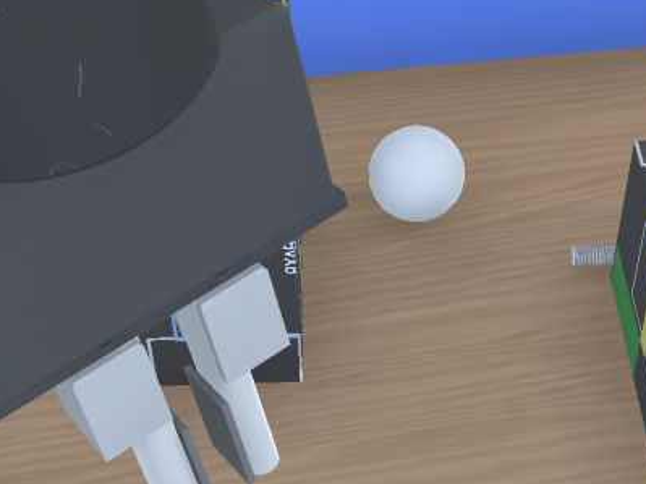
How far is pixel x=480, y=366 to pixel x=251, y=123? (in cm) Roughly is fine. Approximately 24 centimetres
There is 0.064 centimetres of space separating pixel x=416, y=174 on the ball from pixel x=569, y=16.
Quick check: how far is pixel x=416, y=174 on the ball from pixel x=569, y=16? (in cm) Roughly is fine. Roughly 14 centimetres. The 0.064 centimetres figure must have the wrong number or unit.
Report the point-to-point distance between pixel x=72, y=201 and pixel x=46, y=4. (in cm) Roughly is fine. Approximately 6 centimetres
